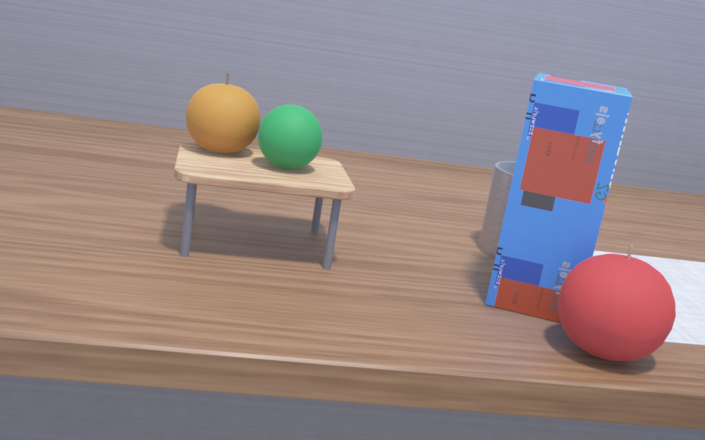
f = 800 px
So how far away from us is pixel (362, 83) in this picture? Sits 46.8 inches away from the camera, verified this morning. 46.8 inches
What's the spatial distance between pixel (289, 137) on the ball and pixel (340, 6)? 20.9 inches
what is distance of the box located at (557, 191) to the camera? 25 inches
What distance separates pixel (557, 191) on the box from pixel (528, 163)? 1.2 inches
